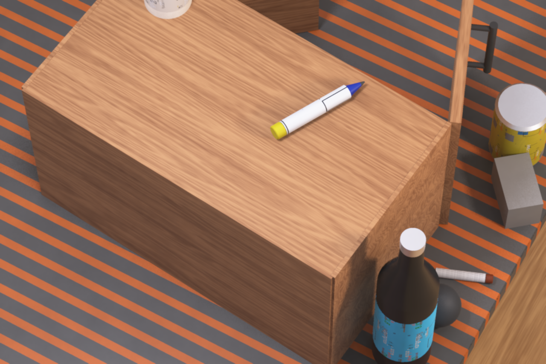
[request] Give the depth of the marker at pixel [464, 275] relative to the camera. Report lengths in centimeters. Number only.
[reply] 296
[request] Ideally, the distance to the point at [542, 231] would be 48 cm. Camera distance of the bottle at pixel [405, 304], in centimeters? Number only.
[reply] 274
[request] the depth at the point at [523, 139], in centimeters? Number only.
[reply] 298
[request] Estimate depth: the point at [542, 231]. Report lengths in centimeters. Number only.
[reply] 383
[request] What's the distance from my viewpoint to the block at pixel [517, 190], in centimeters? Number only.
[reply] 298
